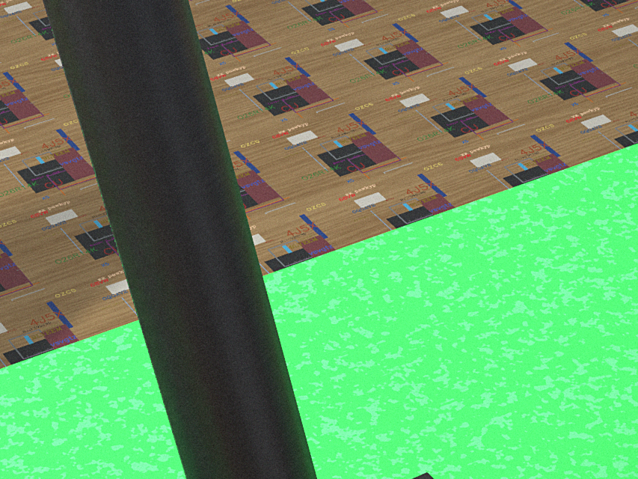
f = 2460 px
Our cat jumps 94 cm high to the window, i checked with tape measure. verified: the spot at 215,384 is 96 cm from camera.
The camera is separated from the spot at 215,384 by 96 cm.
